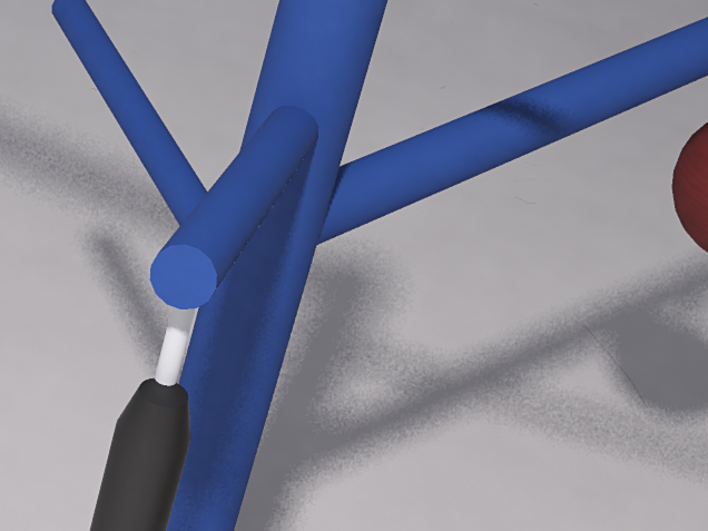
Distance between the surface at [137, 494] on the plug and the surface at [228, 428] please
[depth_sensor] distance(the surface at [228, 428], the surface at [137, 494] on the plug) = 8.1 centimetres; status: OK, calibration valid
8.1 centimetres
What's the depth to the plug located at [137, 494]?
25.2 centimetres
